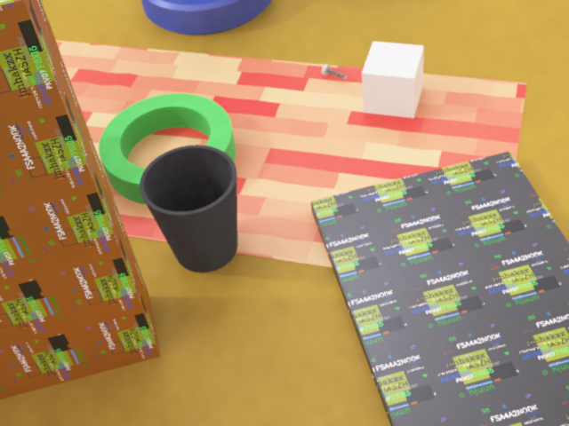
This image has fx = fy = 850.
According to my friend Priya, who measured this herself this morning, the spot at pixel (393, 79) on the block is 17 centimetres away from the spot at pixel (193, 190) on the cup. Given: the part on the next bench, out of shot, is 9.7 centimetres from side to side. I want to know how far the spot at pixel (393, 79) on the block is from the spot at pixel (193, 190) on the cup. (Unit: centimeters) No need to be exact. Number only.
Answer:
17
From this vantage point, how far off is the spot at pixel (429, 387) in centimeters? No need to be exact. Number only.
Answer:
48
